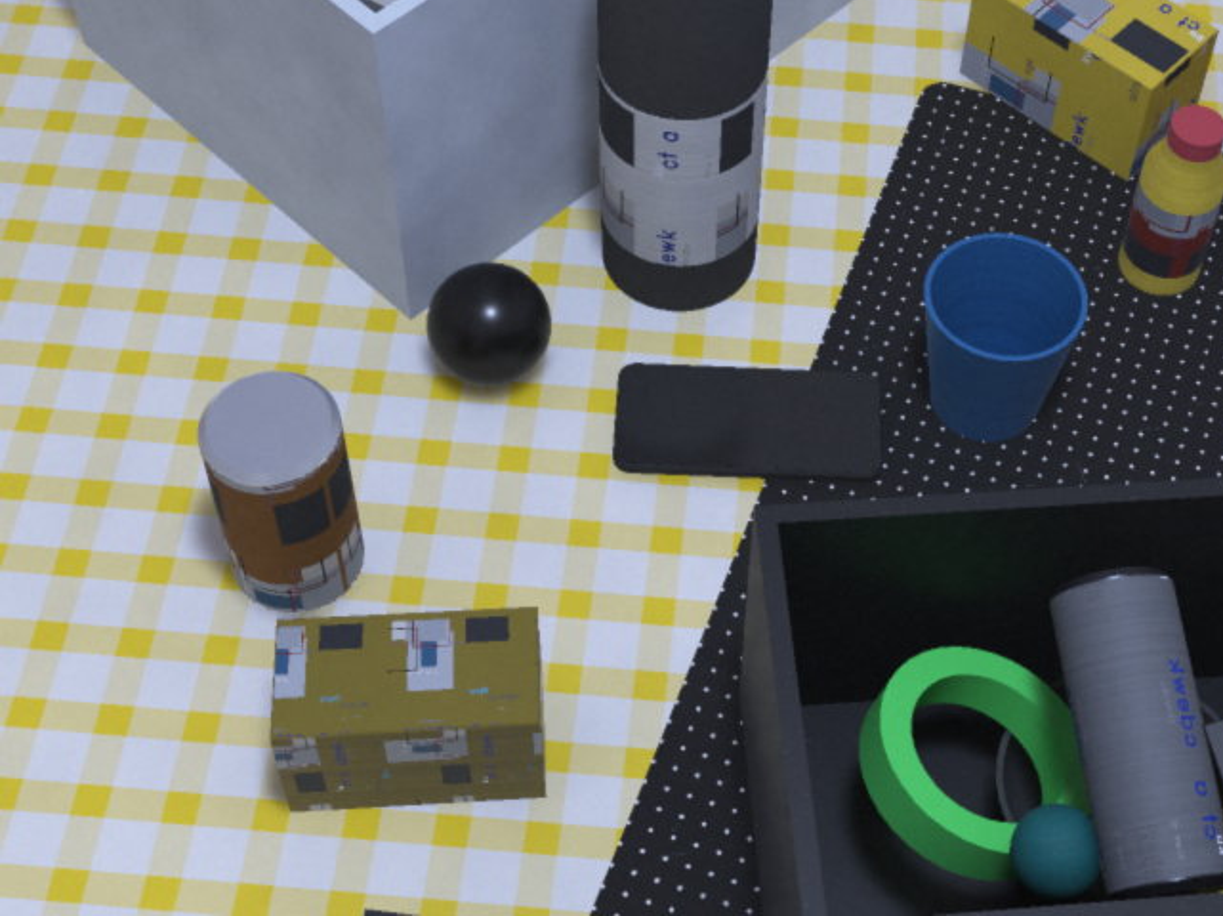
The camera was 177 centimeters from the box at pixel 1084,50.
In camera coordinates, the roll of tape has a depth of 133 centimeters.
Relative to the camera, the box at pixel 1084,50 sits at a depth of 177 centimeters.
